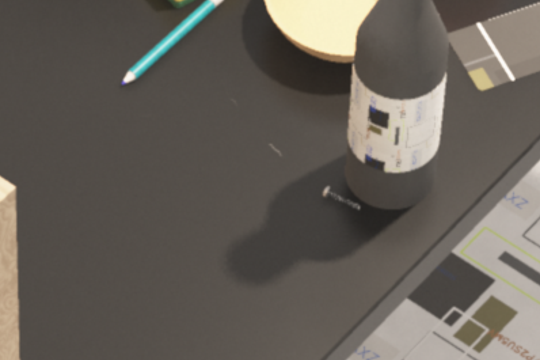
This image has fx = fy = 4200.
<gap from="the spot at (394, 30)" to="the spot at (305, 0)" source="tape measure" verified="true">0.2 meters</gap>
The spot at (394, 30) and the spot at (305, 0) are 0.2 meters apart.
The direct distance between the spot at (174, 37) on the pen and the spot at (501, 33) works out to 0.19 meters.
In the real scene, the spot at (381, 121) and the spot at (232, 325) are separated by 0.14 meters, point to point.
